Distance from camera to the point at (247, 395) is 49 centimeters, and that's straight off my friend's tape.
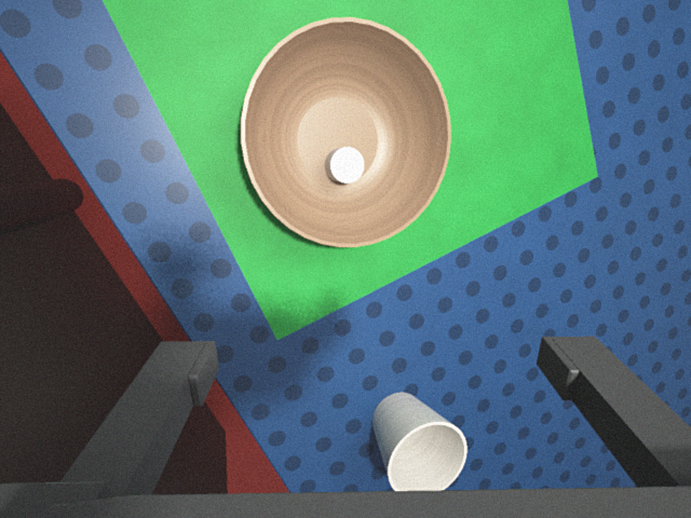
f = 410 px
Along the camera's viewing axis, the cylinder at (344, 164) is 43 centimeters out.
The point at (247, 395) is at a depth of 49 centimeters.
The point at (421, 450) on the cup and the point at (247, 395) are 24 centimeters apart.
